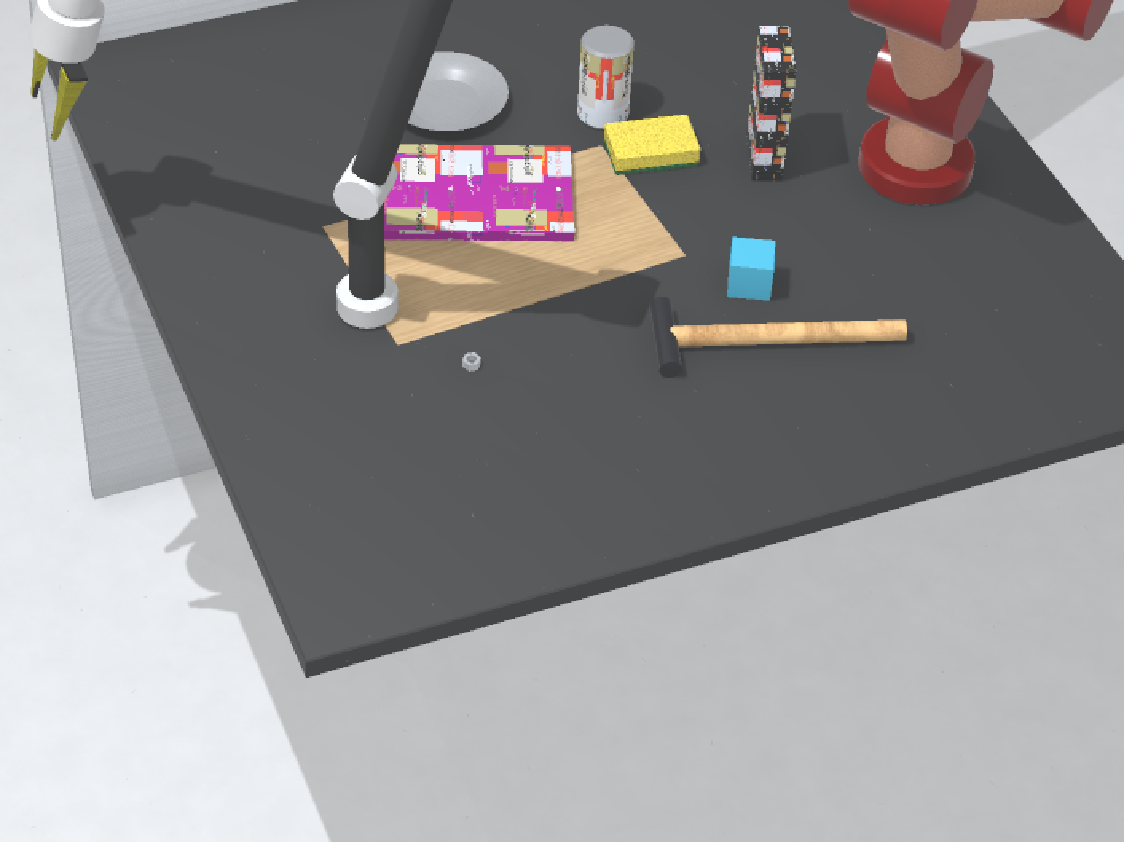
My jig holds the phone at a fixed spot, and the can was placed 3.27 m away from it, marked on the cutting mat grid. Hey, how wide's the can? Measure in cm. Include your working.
Distance from the camera = 327.0 cm (from the question)
Endpoints: (579, 75), (630, 78)
Size in pixels = sqrt((630 - 579)**2 + (78 - 75)**2) = 51 px
Focal length ~ 2620 px
Actual size = distance from the camera * size in pixels / focal length = 327.0 * 51 / 2620 = 6.4 cm
